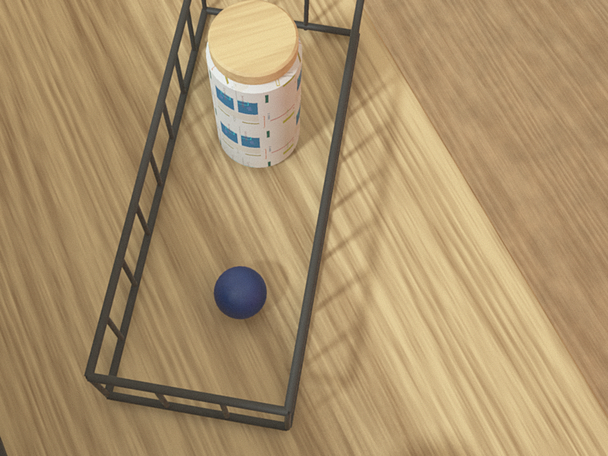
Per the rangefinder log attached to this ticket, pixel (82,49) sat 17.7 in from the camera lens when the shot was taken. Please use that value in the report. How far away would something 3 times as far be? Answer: 53.1 in
